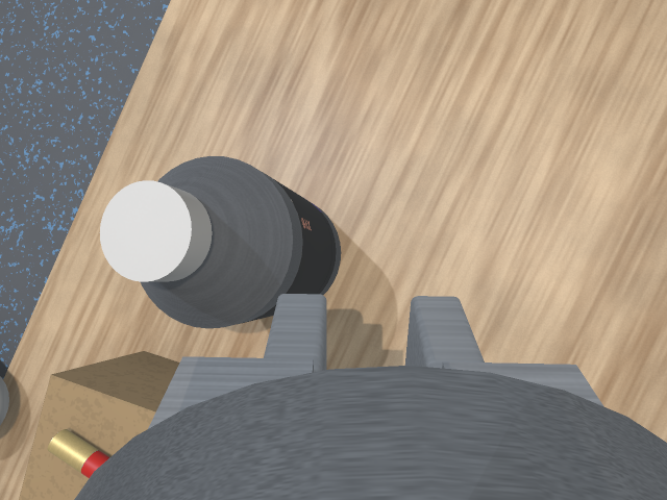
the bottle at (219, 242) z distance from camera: 15 centimetres
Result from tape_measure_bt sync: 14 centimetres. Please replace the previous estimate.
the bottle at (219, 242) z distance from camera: 14 centimetres
